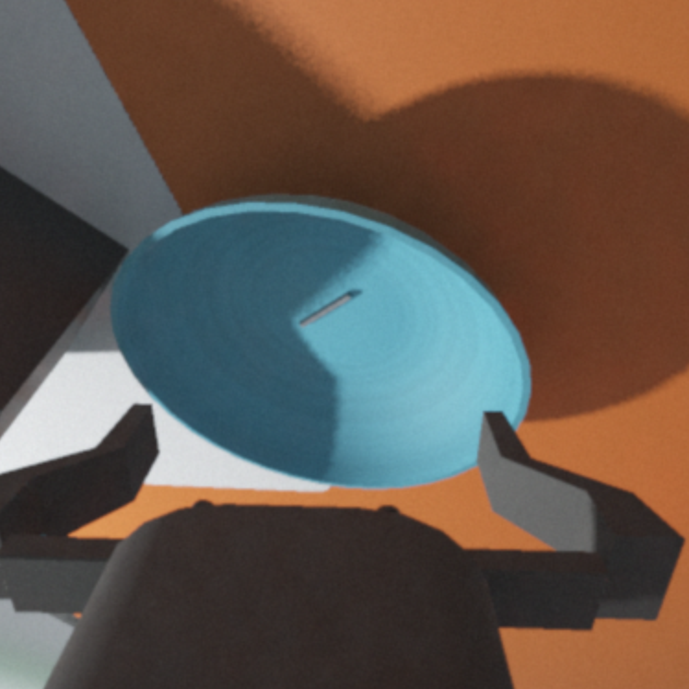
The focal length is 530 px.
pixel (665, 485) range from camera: 32 cm.
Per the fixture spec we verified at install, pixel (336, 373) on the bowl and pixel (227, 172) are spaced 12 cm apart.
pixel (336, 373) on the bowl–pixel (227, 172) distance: 12 cm.
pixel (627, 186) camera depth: 18 cm.
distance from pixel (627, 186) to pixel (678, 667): 53 cm.
